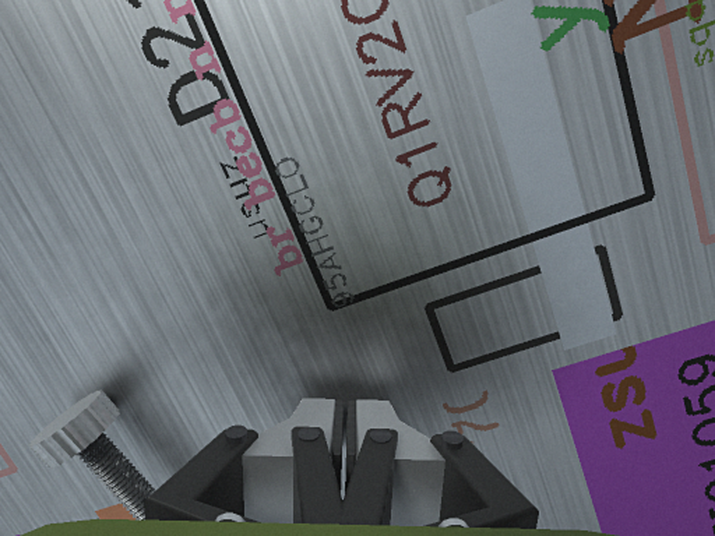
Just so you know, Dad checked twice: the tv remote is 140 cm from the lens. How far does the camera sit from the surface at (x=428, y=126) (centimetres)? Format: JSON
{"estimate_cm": 11.1}

